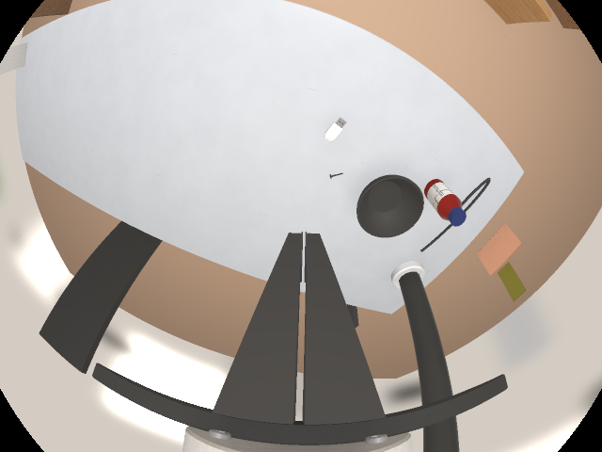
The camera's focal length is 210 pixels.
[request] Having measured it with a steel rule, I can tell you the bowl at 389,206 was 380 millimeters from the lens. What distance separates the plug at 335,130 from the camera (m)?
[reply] around 0.301 m
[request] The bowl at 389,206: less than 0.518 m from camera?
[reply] yes
